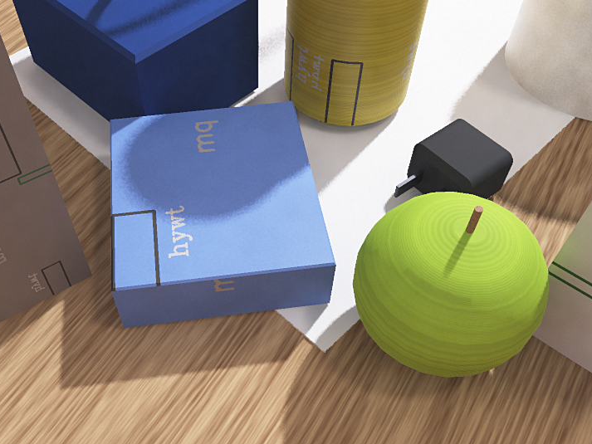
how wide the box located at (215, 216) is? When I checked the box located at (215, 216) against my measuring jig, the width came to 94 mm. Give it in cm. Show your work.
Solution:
Actual span: about 9.4 cm (as stated)
No estimate is needed, so the answer is 9.4 cm.
